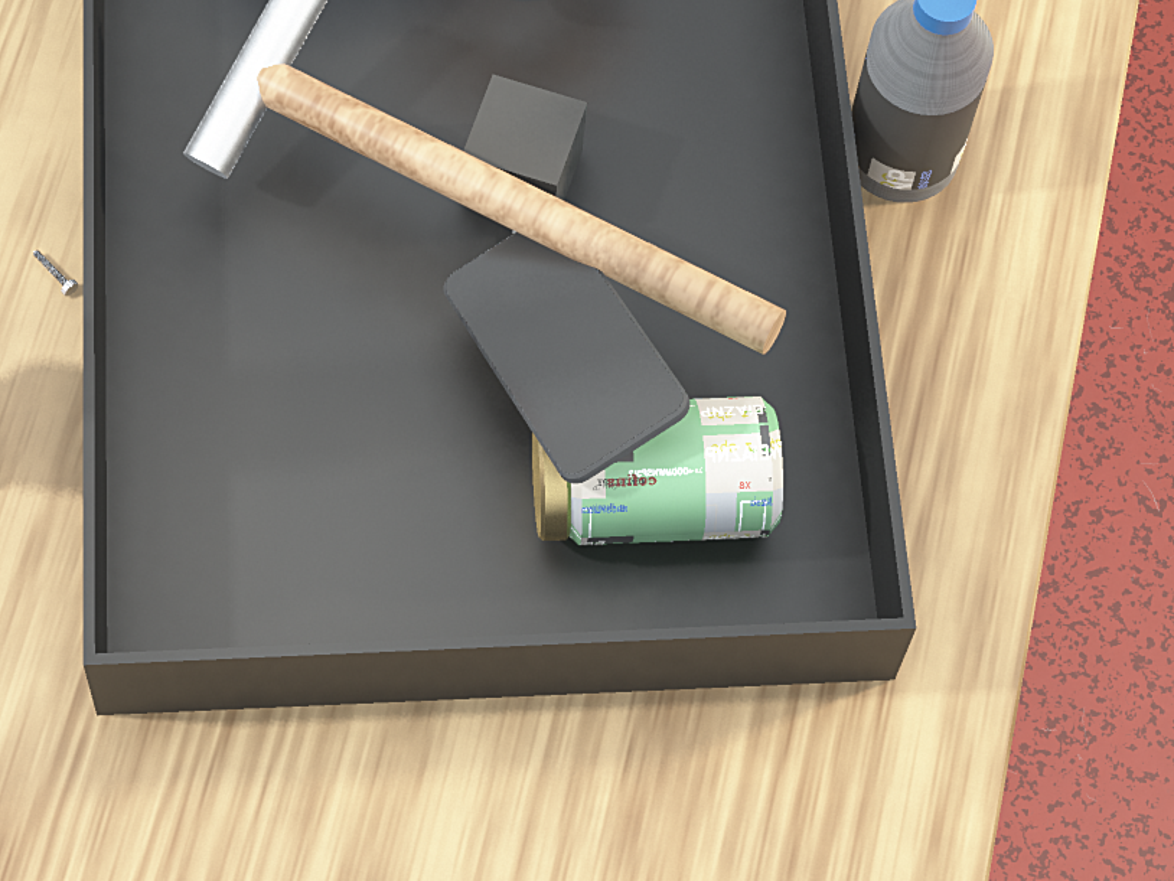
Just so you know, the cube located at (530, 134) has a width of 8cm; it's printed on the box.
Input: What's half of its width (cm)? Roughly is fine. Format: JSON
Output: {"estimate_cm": 4}
